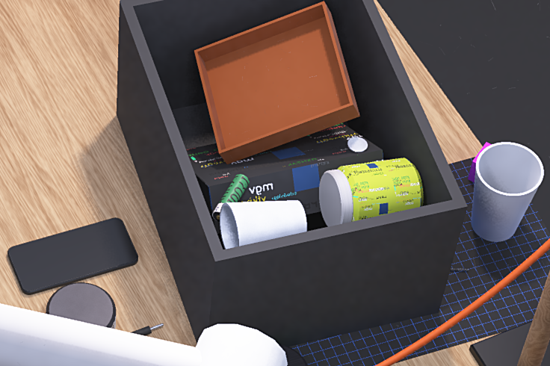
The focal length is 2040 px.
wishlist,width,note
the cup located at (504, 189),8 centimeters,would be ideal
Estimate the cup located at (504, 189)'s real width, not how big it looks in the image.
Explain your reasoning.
Depth: about 247.9 cm
Edge pixels: (474, 177), (528, 205)
Size in pixels = sqrt((528 - 474)^2 + (205 - 177)^2) = 61 px
Real size = depth * size in pixels / focal length = 247.9 * 61 / 2040 = 7.4 cm
